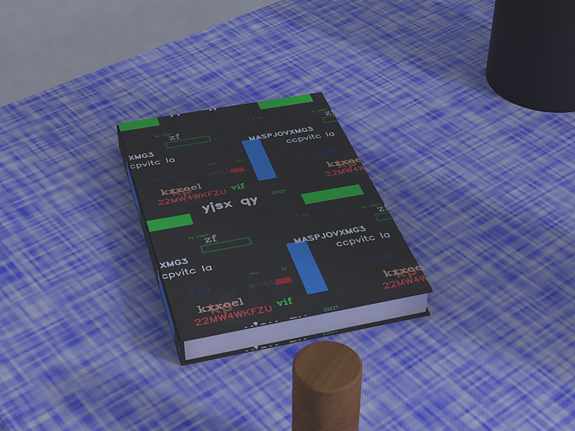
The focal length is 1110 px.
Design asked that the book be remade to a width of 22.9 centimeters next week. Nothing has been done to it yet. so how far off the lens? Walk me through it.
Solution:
Real size ≈ 12.0 cm
Endpoints: (147, 245), (380, 197)
Size in pixels = √((380 - 147)² + (245 - 197)²) = 238 px
Distance from the camera = focal length × real size / size in pixels = 1110 × 12.0 / 238 = 56.0 cm
